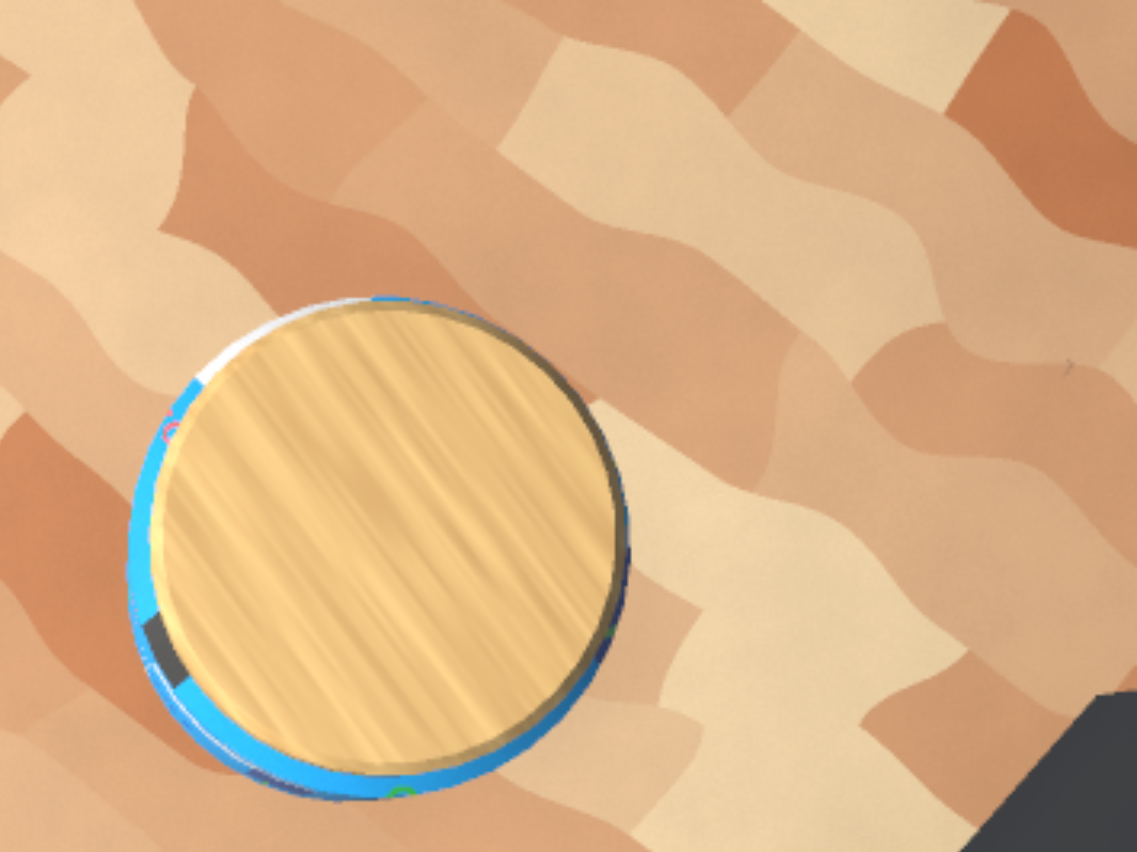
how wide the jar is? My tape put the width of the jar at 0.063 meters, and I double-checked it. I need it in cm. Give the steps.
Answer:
Actual size = 6.3 cm (your figure)
So the width is 6.3 cm.
